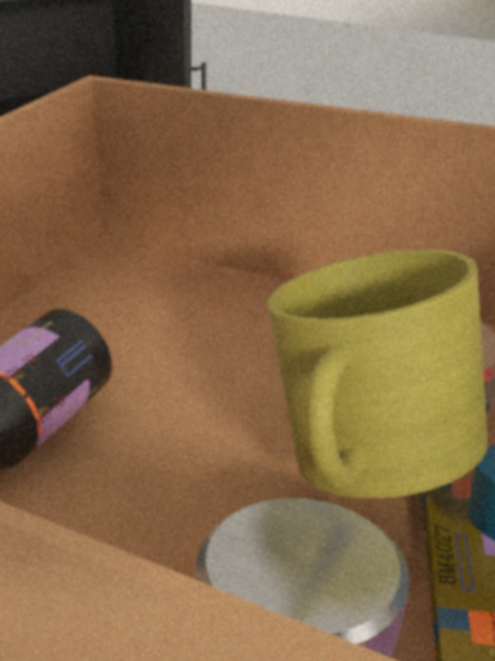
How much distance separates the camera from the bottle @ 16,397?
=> 16.2 inches.
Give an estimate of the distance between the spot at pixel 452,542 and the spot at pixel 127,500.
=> 6.1 inches.
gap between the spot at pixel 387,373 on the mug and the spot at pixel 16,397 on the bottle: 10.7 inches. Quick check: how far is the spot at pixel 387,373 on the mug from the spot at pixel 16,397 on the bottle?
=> 10.7 inches.
